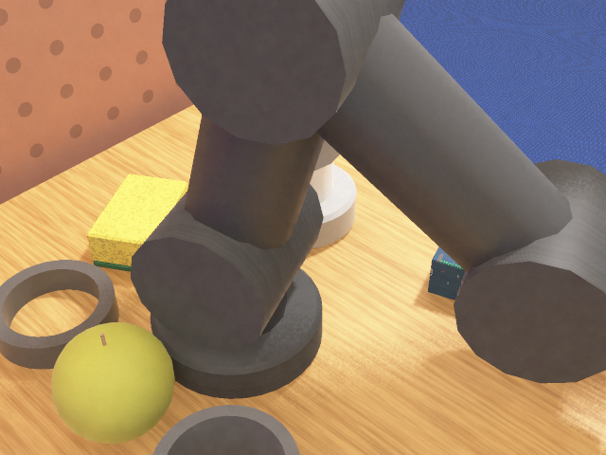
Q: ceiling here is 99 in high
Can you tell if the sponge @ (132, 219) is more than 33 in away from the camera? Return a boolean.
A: false
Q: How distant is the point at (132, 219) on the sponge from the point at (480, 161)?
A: 13.7 in
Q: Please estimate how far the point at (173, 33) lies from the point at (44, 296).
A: 13.5 in
